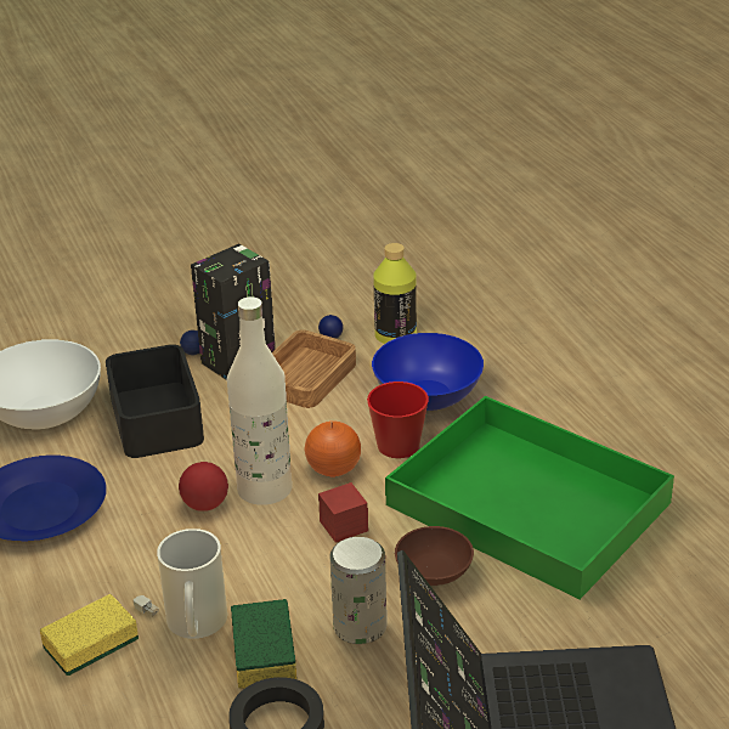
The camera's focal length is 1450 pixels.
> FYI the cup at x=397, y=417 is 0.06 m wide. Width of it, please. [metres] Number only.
0.06
